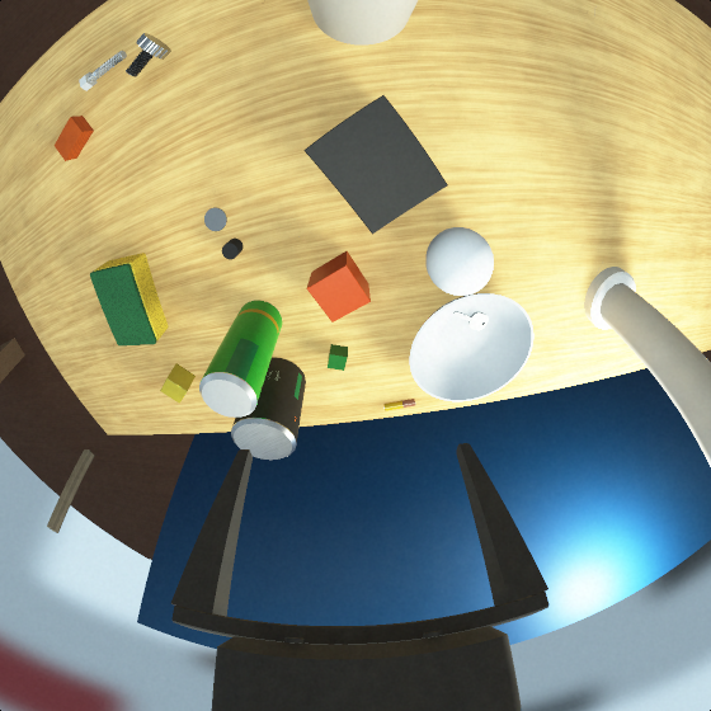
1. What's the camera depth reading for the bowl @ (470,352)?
38.2 cm.
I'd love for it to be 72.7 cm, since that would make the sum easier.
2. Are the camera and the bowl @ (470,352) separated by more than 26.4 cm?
Yes.
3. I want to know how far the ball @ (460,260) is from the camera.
24.9 cm.
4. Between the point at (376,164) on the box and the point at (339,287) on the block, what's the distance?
11.7 cm.
